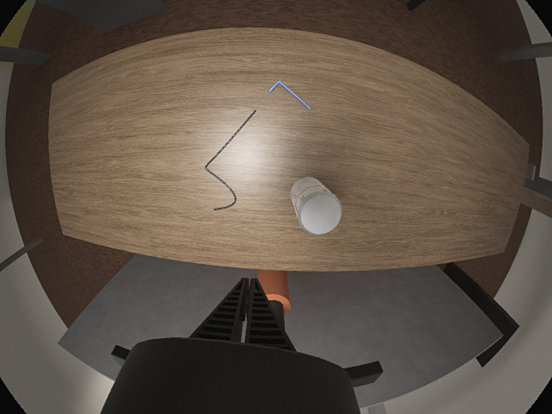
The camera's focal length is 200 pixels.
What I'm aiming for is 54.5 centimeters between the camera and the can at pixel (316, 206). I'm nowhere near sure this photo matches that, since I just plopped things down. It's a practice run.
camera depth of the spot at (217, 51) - 29.6 centimeters.
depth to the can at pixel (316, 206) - 27.1 centimeters.
